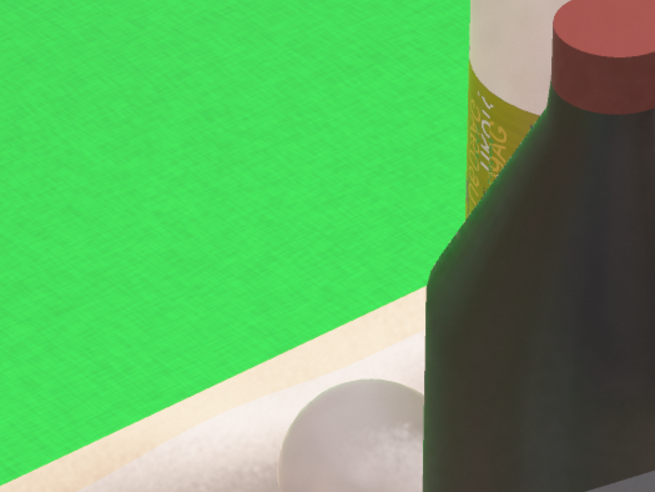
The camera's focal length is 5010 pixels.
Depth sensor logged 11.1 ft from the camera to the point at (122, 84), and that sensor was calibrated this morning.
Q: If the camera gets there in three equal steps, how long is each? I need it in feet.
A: 3.7 ft
